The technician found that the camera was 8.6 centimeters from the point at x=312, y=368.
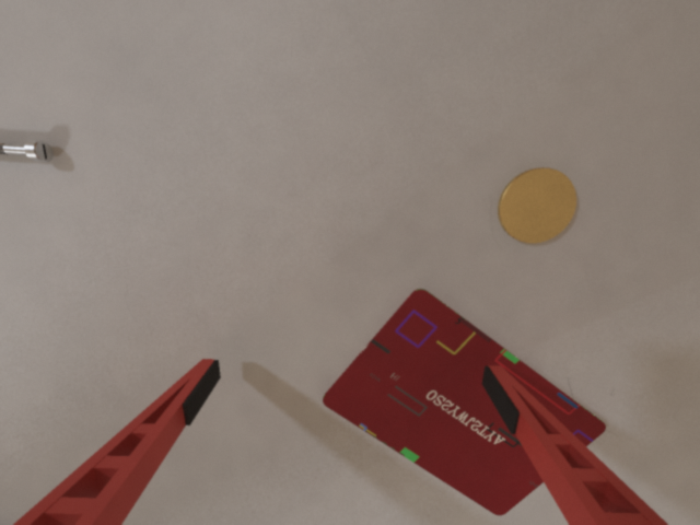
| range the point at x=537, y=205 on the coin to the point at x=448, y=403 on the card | 5.6 centimeters |
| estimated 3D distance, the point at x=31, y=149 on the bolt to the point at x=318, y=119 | 6.2 centimeters |
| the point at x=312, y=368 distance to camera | 8.6 centimeters |
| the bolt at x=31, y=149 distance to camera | 6.8 centimeters |
